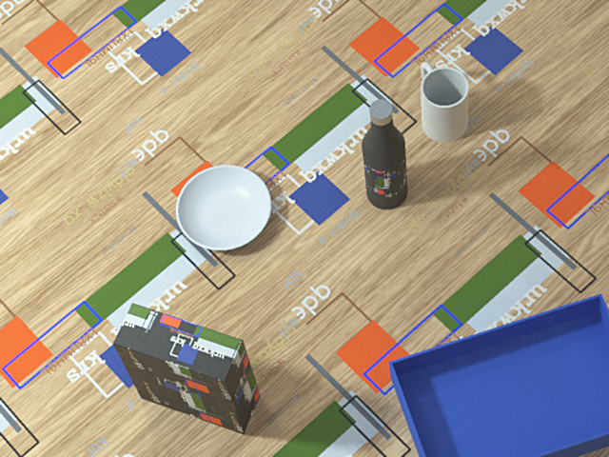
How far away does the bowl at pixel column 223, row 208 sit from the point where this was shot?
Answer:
7.3 feet
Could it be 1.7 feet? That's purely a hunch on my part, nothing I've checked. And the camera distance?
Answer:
7.3 feet
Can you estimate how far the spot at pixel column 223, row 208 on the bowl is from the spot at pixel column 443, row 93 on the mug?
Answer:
1.2 feet
